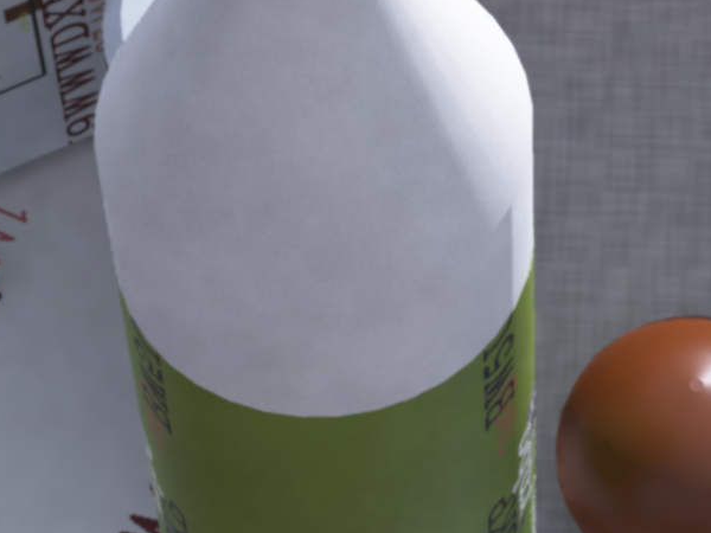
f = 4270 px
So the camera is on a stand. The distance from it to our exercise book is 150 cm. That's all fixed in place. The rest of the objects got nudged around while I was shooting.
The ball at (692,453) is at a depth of 85 cm.
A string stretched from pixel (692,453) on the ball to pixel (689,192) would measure 11 cm.
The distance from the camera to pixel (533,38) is 97 cm.
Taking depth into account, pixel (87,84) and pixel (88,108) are 1 cm apart.
